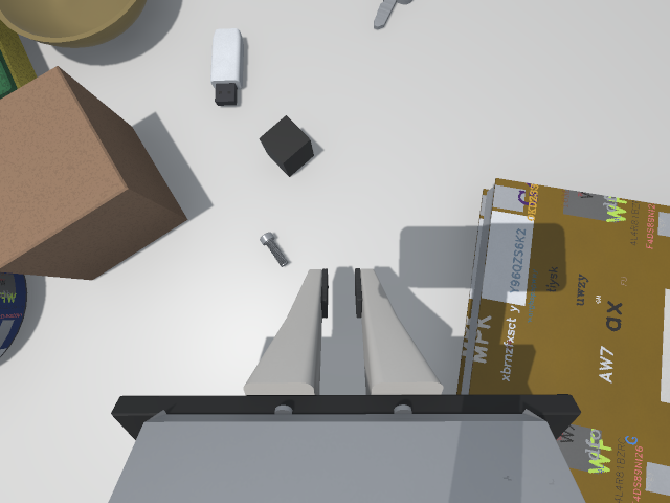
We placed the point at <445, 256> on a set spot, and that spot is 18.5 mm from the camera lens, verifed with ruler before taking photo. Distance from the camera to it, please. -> About 18.5 centimeters, going by the photo. Is 18.5 mm a typo?
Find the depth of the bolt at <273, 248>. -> 18.3 centimeters or so.
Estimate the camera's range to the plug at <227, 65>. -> Maybe 19.7 centimeters.
